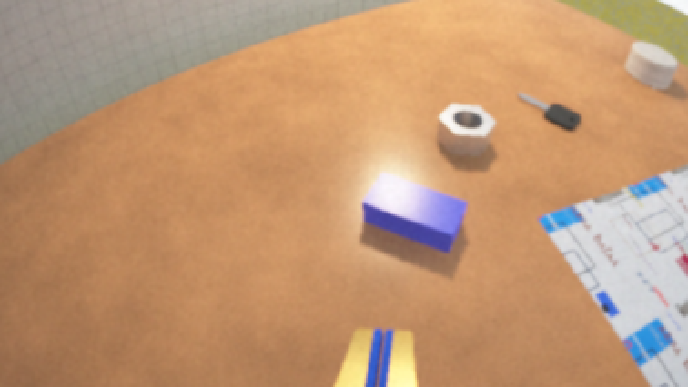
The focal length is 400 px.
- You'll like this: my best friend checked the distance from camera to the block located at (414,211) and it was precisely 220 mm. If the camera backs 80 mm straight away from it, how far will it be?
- 300 mm
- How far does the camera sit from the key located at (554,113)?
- About 303 mm
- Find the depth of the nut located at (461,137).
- About 264 mm
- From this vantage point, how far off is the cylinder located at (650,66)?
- About 332 mm
